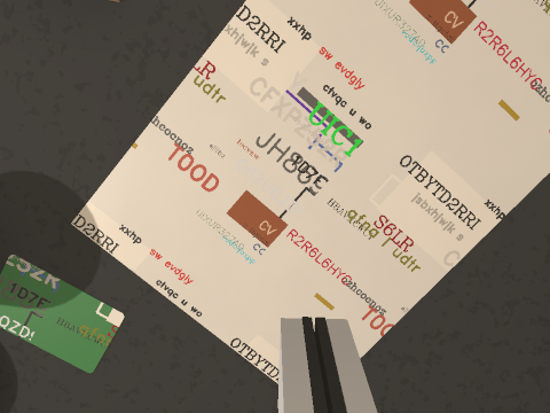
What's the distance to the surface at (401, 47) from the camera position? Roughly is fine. 27 centimetres.
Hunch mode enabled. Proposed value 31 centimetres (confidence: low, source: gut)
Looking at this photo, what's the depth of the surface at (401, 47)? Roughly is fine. 27 centimetres.
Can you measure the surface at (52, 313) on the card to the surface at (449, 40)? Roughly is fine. 31 centimetres.
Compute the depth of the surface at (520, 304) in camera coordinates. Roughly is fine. 31 centimetres.
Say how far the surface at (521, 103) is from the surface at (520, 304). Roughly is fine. 13 centimetres.
